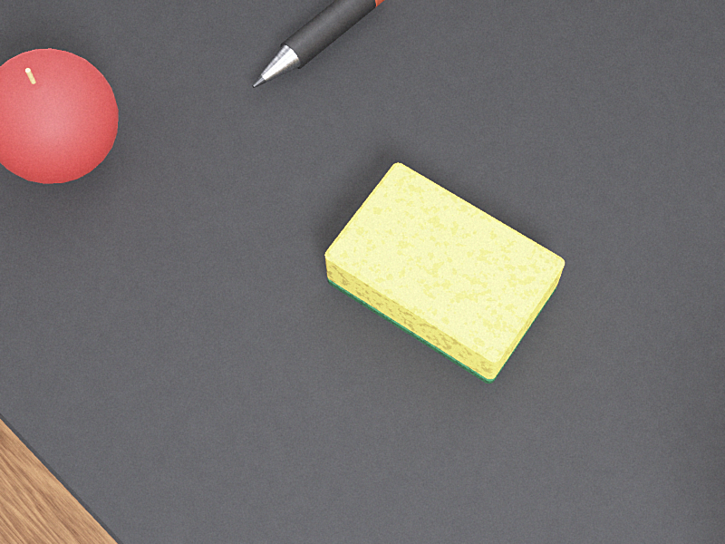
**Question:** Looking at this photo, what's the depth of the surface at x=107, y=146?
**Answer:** 609 millimeters.

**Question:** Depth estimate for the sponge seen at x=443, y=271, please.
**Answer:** 571 millimeters.

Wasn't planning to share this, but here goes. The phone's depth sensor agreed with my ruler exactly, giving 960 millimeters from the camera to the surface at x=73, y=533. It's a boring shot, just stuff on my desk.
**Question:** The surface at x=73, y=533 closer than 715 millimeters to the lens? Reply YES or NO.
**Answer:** NO.

